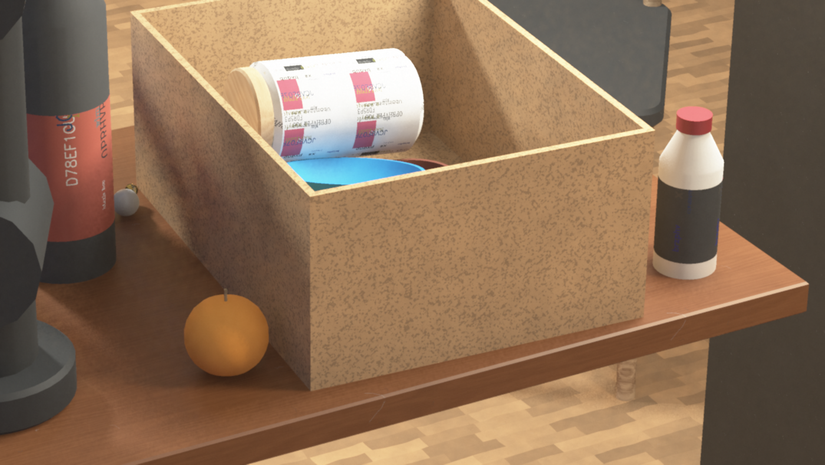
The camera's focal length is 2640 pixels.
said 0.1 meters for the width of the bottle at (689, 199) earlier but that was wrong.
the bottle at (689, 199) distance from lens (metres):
2.21
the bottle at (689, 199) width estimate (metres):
0.05
